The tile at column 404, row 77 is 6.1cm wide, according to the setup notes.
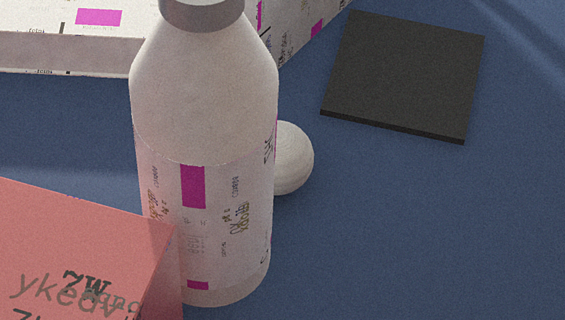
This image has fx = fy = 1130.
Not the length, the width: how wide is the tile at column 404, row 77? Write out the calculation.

Physical span = 6.1 cm (from the question)
No estimate is needed, so the answer is 6.1 cm.
